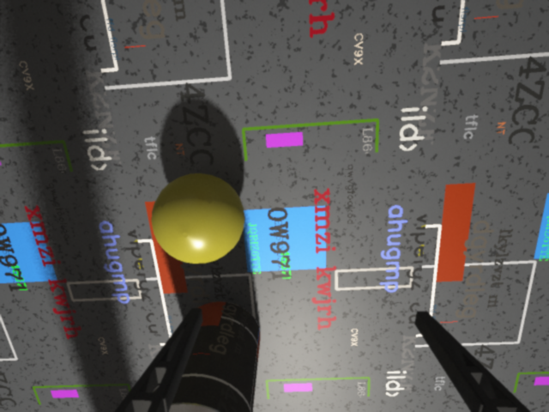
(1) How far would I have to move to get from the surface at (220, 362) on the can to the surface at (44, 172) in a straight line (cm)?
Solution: 21.4
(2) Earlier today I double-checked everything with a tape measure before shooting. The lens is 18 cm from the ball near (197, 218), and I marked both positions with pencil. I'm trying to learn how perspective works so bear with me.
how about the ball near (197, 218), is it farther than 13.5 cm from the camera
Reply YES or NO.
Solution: YES
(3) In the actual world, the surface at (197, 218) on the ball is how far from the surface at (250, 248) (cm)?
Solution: 8.5
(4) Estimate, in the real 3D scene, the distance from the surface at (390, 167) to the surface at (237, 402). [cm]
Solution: 20.3
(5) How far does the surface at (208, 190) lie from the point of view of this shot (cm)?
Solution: 18.9
